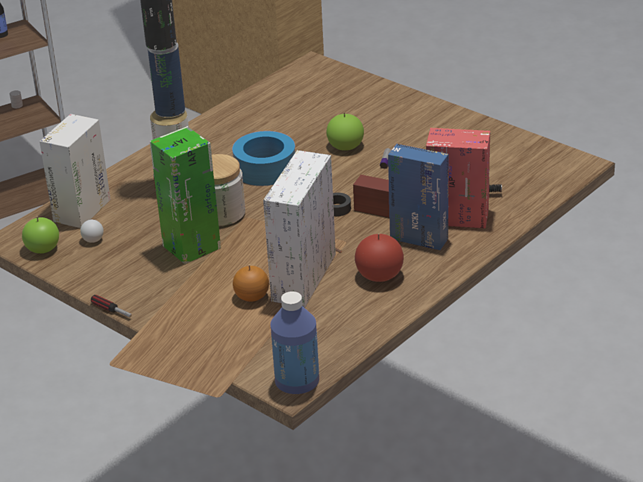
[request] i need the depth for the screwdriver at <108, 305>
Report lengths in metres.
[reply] 2.49 m
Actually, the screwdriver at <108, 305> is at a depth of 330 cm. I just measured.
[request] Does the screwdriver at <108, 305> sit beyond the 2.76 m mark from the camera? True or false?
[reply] true
